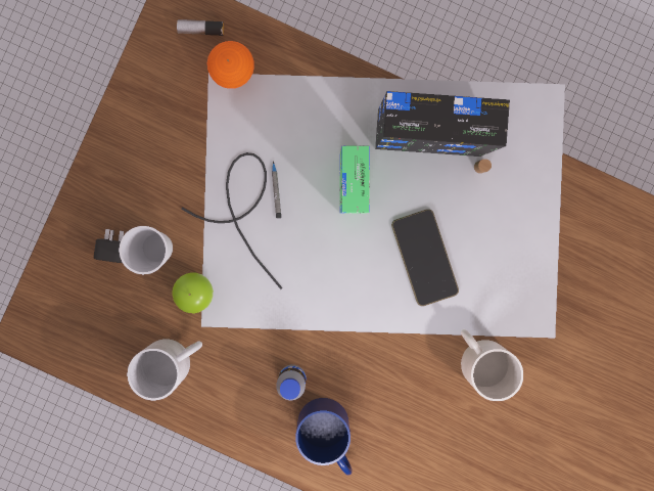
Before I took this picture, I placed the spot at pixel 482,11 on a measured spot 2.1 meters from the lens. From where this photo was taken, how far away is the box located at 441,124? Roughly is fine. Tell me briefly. 1.2 meters.
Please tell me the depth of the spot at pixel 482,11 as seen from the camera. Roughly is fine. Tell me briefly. That's given as 2.1 meters.
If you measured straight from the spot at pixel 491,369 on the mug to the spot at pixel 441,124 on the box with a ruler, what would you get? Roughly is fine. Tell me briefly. I get 0.4 meters.
